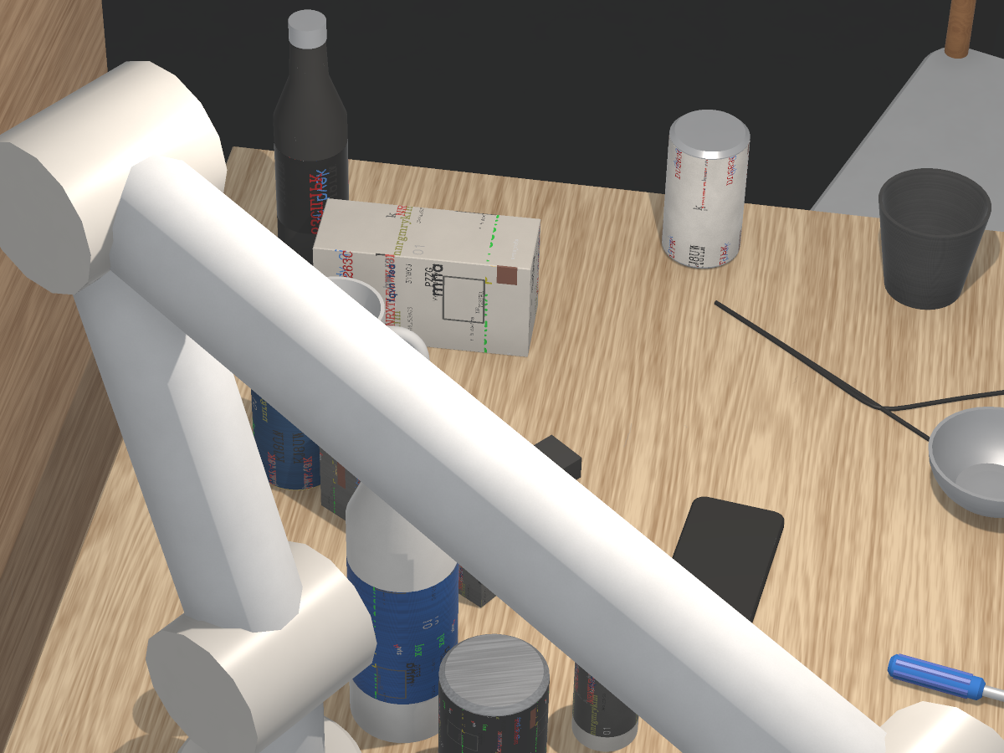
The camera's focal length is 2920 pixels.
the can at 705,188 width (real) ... 0.07 m
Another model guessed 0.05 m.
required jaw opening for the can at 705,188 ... 0.07 m
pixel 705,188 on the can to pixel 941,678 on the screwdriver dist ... 0.5 m
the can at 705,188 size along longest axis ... 0.13 m
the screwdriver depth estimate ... 2.08 m
